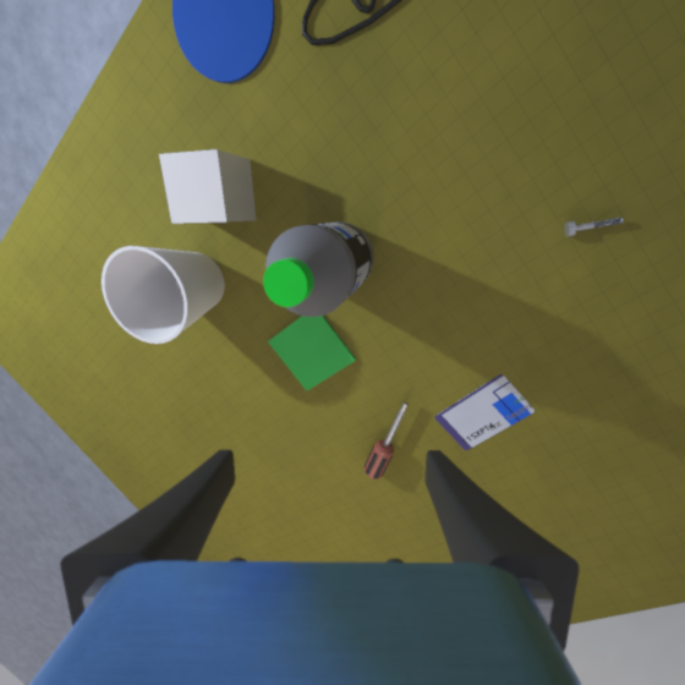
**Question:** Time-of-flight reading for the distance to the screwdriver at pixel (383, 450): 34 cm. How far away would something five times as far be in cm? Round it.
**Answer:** 170 cm

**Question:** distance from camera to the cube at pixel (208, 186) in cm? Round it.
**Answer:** 26 cm

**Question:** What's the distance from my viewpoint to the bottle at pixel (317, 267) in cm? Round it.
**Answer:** 20 cm

